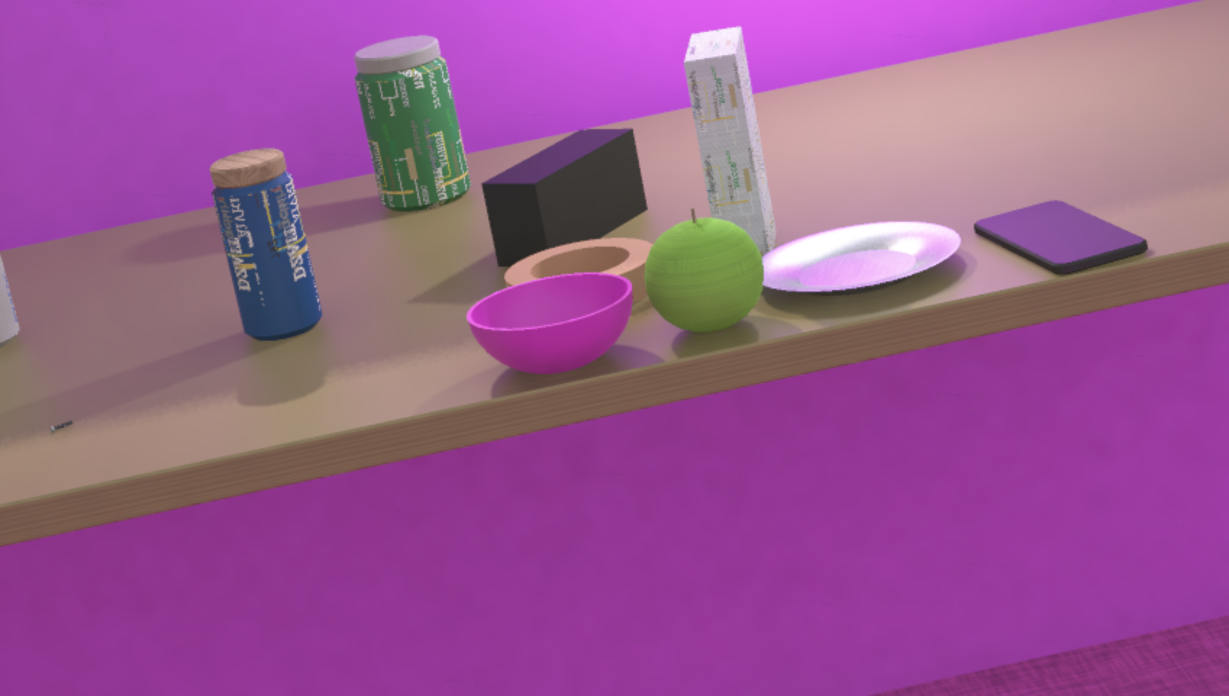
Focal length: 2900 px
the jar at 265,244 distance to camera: 2.18 metres
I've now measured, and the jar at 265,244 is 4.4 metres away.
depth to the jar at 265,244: 4.4 metres
